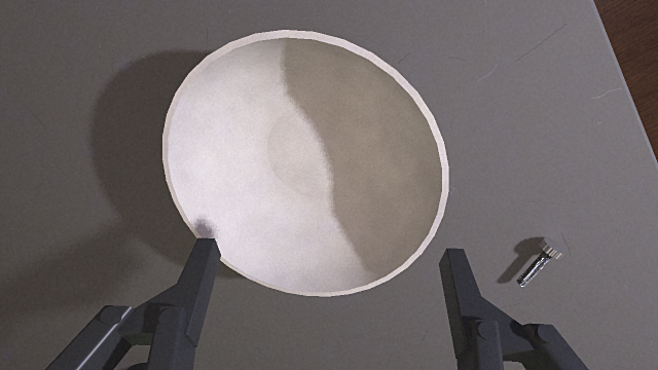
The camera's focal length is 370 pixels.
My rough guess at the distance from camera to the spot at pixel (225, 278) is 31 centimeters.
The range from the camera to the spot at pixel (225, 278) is 29 centimeters.
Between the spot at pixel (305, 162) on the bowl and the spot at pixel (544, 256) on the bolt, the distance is 15 centimeters.
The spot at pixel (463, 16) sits 18 centimeters from the camera.
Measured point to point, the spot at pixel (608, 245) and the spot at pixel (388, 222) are 13 centimeters apart.
